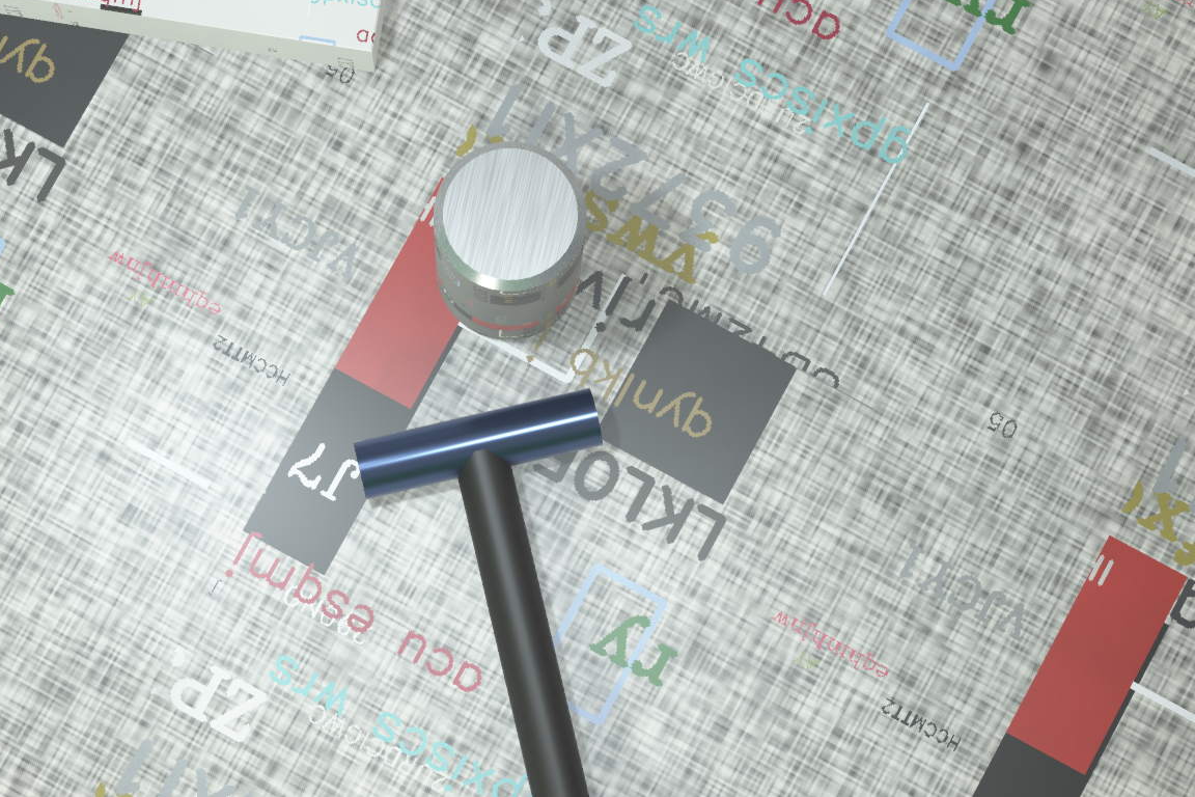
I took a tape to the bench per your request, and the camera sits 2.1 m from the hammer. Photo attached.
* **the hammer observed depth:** 2.1 m
